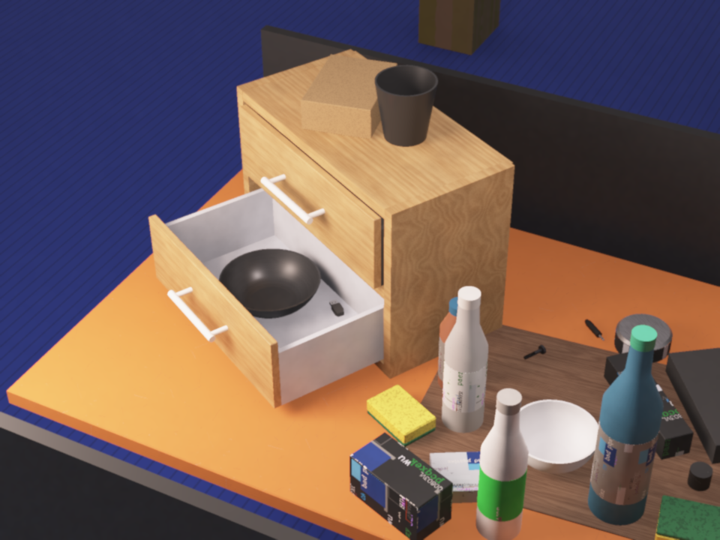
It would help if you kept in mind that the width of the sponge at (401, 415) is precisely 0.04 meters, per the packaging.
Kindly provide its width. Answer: 0.04 meters.
